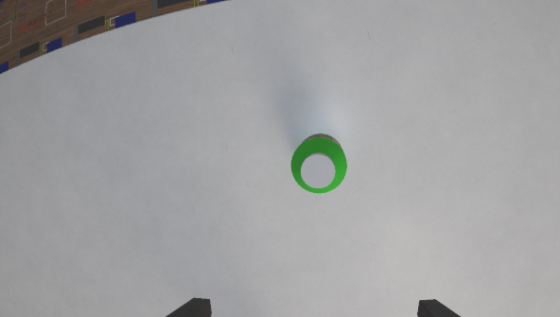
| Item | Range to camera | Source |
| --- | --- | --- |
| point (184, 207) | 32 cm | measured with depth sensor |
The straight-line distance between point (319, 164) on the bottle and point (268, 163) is 9.3 cm.
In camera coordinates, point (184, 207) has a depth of 32 cm.
